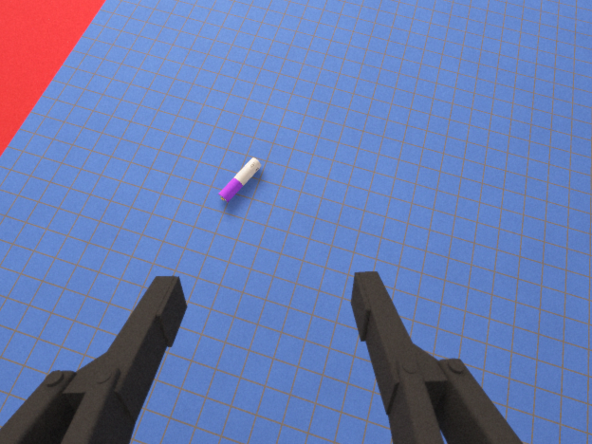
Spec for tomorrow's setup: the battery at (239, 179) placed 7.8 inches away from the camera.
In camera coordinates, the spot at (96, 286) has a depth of 8.9 inches.
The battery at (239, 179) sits 9.5 inches from the camera.
